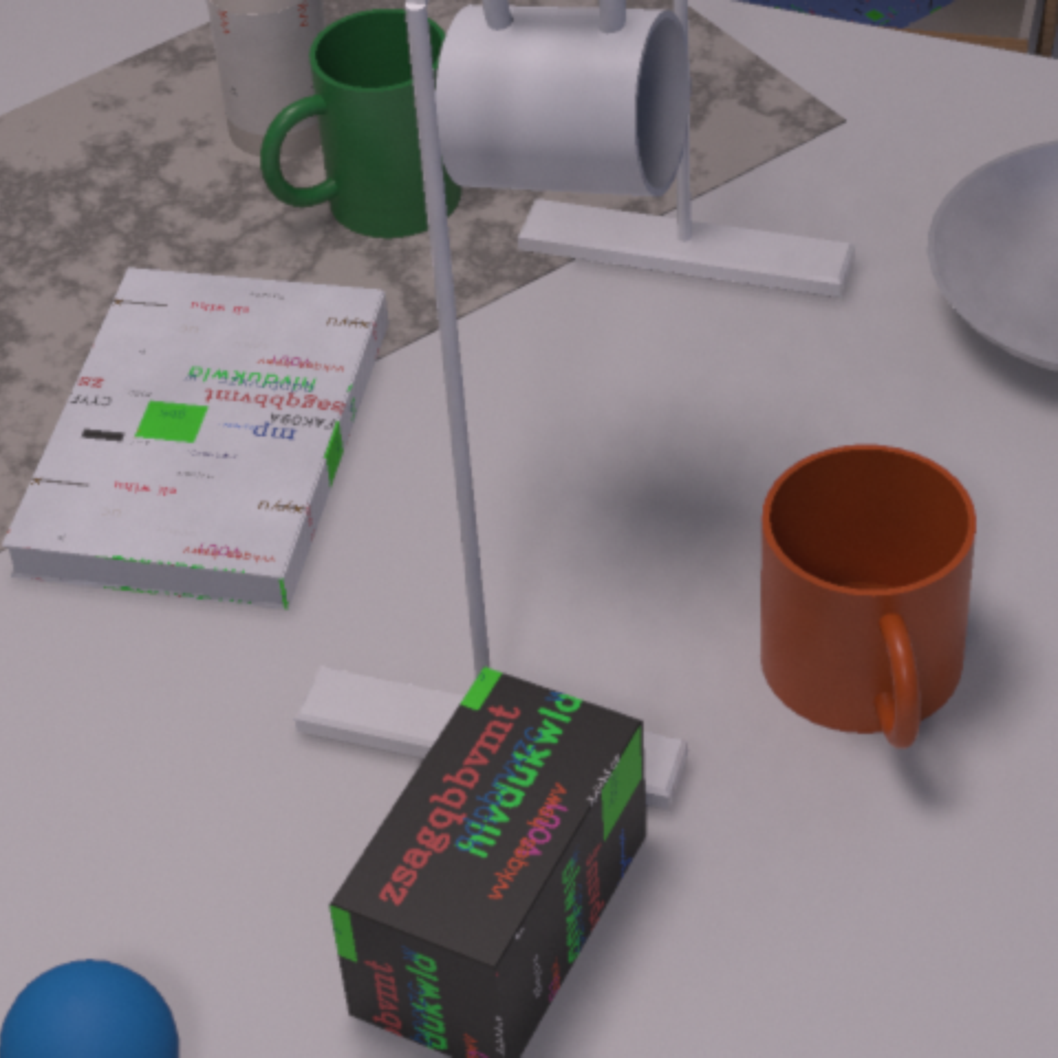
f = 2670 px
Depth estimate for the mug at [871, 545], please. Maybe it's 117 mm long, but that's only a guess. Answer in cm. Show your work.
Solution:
Actual size ~ 11.6 cm
Endpoints: (849, 730), (876, 447)
Size in the image = sqrt((876 - 849)**2 + (730 - 447)**2) = 284 px
Depth = focal length * actual size / size in the image = 2670 * 11.6 / 284 = 109.1 cm
